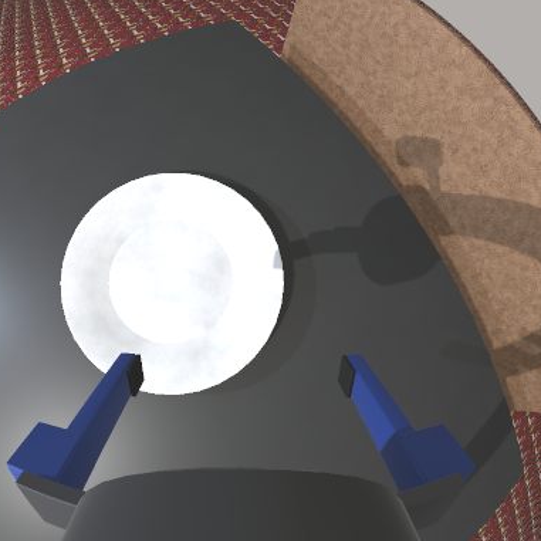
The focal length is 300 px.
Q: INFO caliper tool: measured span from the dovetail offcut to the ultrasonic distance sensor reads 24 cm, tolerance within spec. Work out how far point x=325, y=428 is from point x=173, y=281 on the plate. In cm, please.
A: 23.7 cm
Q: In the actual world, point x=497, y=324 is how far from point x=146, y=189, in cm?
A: 70.9 cm
